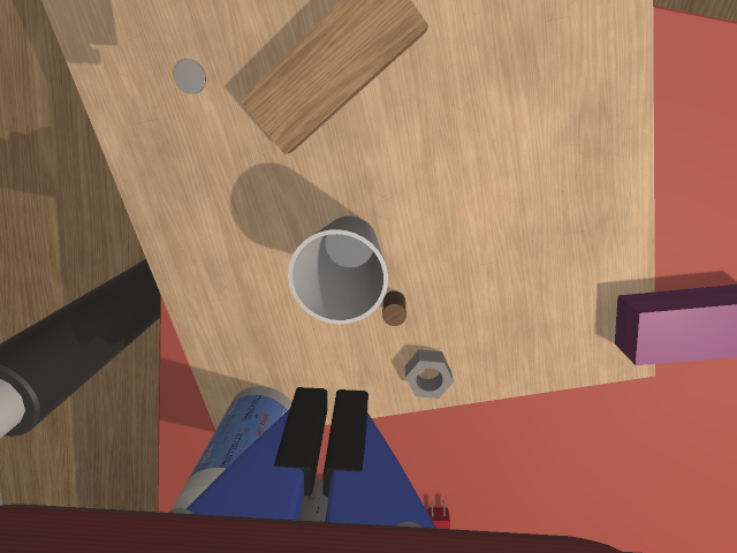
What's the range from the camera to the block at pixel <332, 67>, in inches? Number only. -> 12.4
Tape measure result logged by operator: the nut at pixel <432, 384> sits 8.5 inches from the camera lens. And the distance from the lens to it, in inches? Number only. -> 8.5
